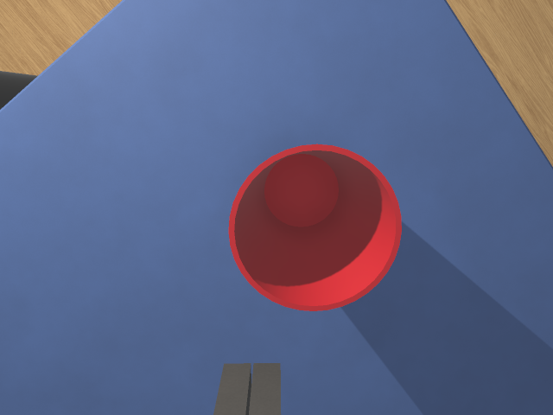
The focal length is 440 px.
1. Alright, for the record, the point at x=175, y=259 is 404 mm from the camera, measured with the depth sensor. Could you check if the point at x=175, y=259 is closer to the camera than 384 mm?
No.
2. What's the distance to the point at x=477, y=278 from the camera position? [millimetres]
411 mm.
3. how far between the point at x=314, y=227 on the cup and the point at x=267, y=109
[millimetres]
110 mm.
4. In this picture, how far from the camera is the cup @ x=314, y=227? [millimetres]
386 mm.
